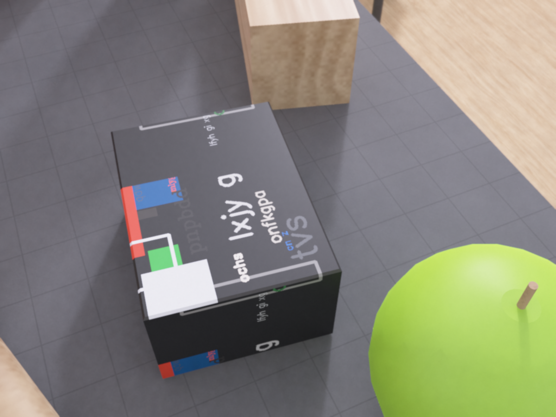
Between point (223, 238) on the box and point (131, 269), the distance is 2.5 in.
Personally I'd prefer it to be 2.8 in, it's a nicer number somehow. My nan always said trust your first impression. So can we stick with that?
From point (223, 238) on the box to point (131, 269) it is 2.5 in.
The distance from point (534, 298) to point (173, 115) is 8.1 in.
